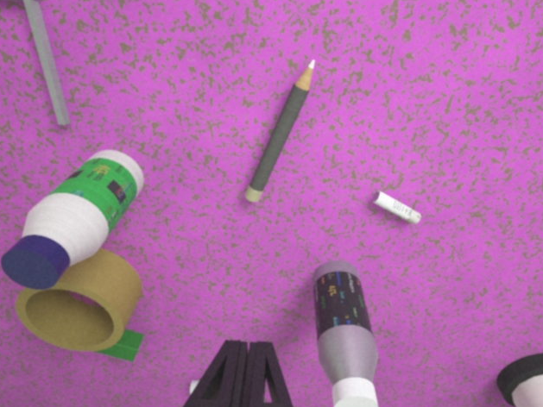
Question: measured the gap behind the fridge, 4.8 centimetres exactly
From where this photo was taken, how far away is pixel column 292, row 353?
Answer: 41.3 centimetres.

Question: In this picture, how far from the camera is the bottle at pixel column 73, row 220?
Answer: 21.5 centimetres.

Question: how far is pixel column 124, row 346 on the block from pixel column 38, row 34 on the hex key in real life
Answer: 30.4 centimetres.

